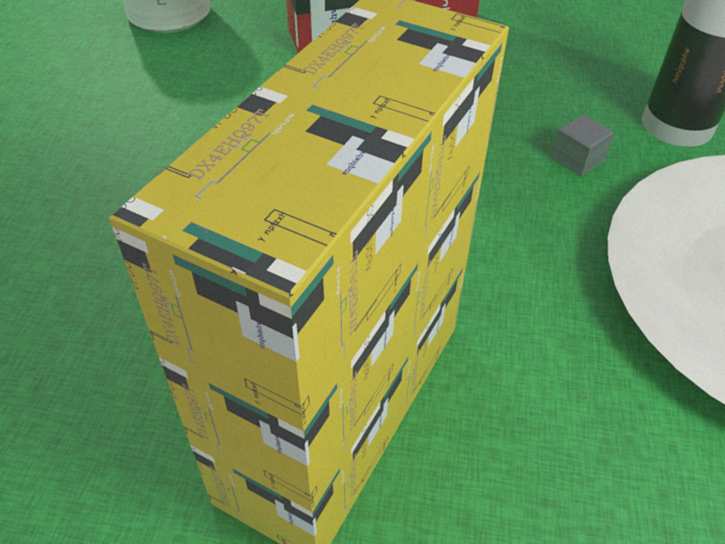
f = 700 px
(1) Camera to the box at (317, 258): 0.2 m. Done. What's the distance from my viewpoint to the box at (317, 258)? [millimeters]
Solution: 200 millimeters
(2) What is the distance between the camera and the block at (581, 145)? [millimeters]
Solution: around 529 millimeters
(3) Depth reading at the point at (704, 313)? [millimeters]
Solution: around 451 millimeters
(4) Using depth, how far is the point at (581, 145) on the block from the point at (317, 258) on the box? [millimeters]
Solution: around 386 millimeters
